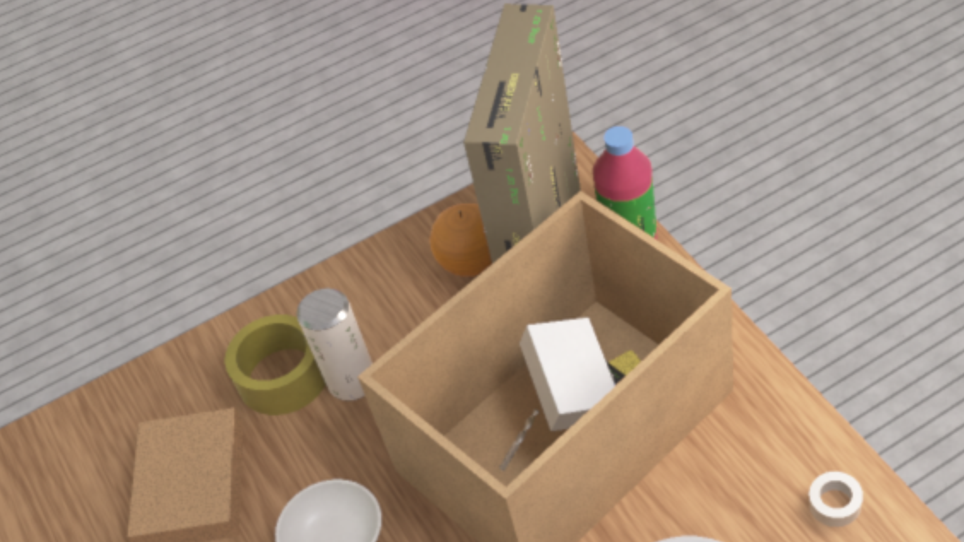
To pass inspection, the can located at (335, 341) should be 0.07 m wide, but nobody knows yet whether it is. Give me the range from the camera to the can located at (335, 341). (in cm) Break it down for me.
Physical size: about 5.1 cm
Endpoints: (313, 354), (361, 335)
Size in the image = sqrt((361 - 313)^2 + (354 - 335)^2) = 52 px
Focal length: about 1340 px
Distance = focal length * physical size / size in the image = 1340 * 5.1 / 52 = 131.4 cm
